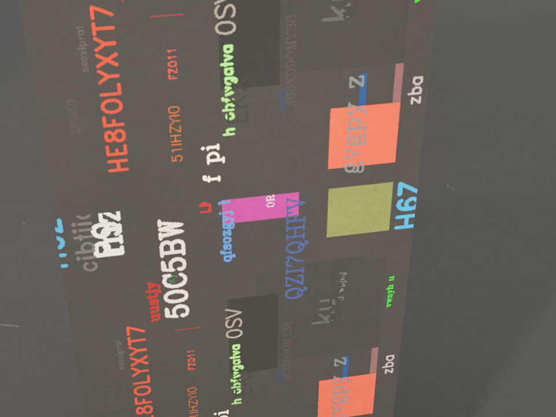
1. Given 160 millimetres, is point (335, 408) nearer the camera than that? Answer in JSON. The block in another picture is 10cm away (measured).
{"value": false}
